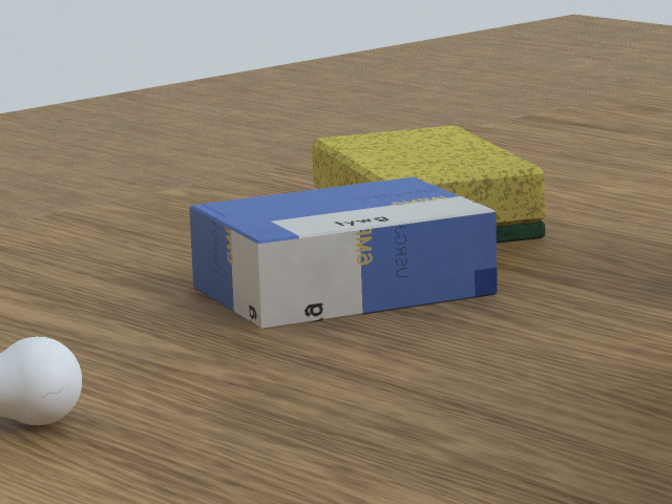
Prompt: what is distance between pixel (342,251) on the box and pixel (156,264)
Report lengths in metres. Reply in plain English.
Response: I get 0.109 m.

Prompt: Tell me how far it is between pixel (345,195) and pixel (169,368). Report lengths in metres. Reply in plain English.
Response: Estimated: 0.12 m.

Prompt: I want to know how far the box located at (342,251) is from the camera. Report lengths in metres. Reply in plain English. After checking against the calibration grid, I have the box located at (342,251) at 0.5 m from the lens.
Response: From what you told me, 0.5 m.

